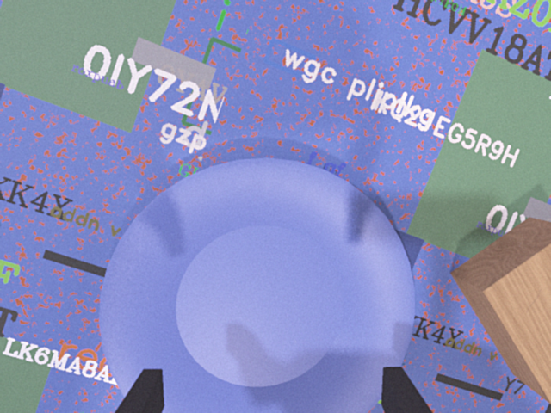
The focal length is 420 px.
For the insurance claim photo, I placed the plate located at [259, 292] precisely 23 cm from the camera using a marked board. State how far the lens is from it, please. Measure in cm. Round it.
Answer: 23
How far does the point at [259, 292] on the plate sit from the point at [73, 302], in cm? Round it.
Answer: 10
